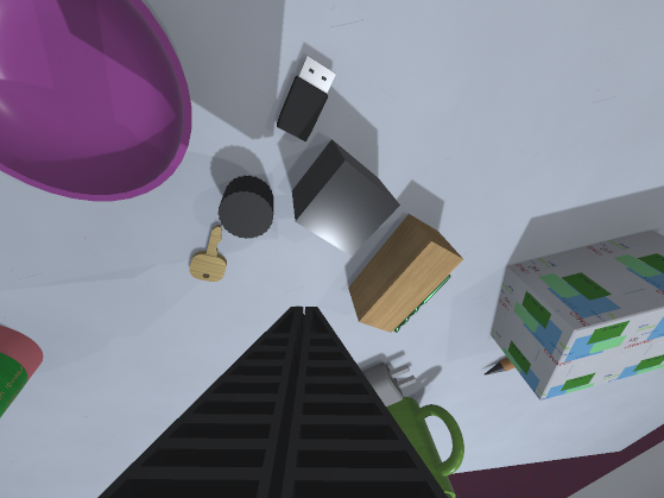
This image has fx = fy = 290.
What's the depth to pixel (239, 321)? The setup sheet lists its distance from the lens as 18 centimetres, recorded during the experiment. That's 18 centimetres.
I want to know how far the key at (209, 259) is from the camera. The camera is 14.7 centimetres from the key at (209, 259).
